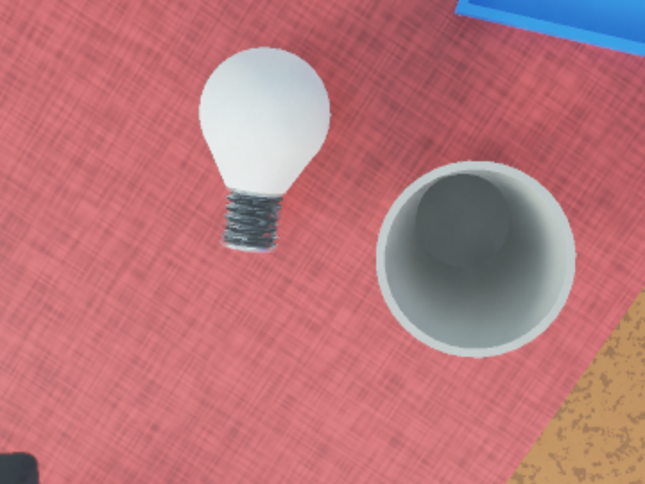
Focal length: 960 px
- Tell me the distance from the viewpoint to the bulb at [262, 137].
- ~0.389 m
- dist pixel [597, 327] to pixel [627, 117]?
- ~0.097 m
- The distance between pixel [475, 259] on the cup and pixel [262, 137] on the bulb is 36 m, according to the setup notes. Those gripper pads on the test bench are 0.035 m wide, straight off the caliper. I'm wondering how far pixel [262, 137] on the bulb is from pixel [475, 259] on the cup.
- Roughly 0.117 m. The 36 m figure must have the wrong number or unit.
